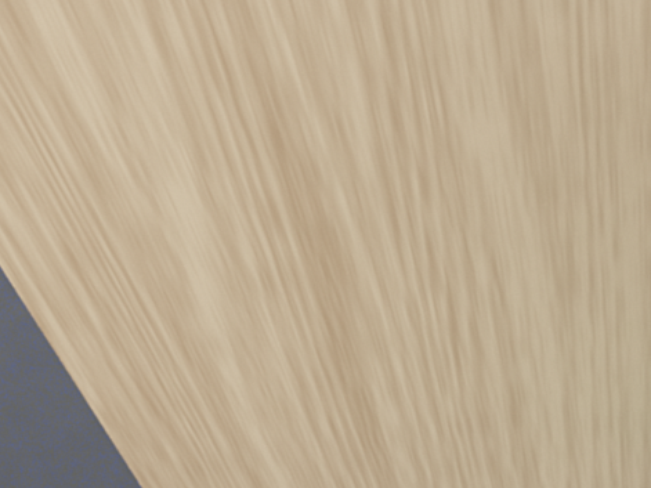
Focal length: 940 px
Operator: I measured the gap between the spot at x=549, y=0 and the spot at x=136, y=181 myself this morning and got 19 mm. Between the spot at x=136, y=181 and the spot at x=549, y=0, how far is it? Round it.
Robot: I think there's been a mix-up: it looks like 19 centimeters, not 19 mm.
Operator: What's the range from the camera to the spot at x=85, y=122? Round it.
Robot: 40 centimeters
